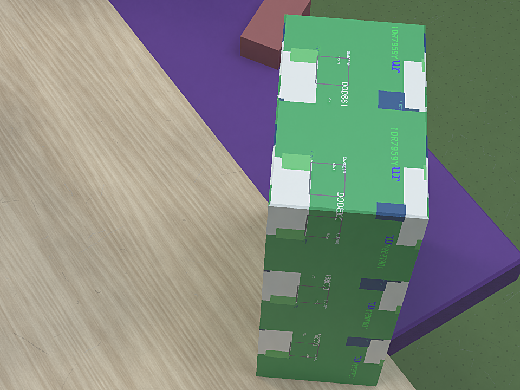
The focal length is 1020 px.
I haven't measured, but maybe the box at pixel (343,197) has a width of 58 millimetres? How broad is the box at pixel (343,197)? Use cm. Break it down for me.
Depth ≈ 39.3 cm
Edge pixels: (269, 195), (428, 208)
Size in the image = √((428 - 269)² + (208 - 195)²) = 160 px
Real size = depth · size in the image / focal length = 39.3 · 160 / 1020 = 6.2 cm
